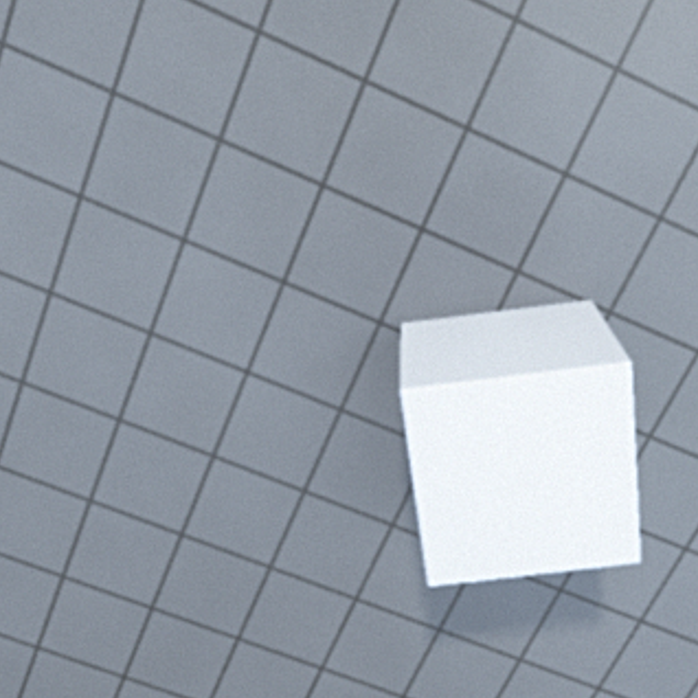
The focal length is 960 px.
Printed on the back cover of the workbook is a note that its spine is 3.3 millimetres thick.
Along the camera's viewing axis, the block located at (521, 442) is 183 millimetres out.
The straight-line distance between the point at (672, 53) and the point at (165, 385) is 134 millimetres.
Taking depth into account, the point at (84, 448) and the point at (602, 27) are 151 millimetres apart.
